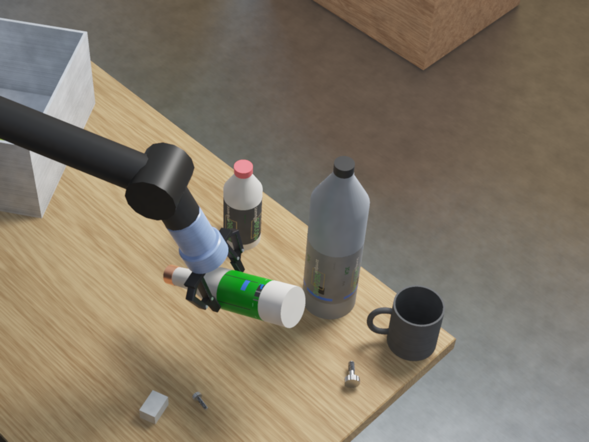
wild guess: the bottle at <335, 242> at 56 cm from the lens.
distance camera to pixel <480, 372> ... 258 cm.
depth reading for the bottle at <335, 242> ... 164 cm.
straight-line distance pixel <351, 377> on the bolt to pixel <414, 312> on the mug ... 16 cm.
